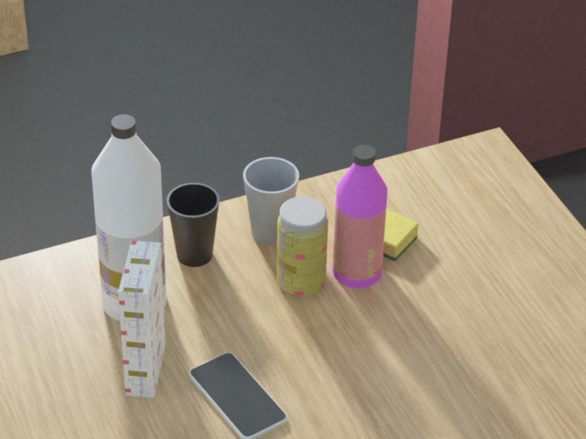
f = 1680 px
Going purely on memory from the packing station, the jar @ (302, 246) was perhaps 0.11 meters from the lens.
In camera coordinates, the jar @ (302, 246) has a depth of 2.24 meters.
